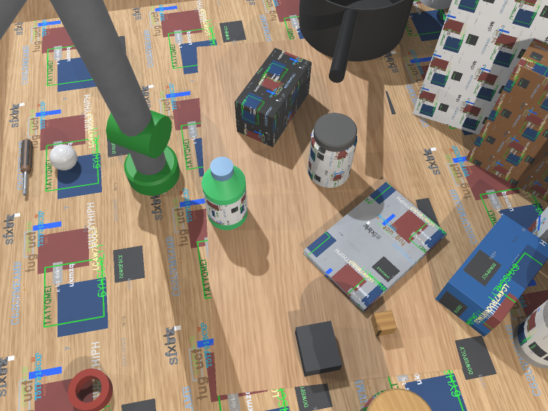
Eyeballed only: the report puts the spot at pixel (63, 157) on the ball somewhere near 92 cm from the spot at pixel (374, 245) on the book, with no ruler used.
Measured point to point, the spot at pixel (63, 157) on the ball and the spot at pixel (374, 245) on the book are 47.7 cm apart.
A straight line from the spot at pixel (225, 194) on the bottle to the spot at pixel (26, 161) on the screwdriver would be 34.1 cm long.
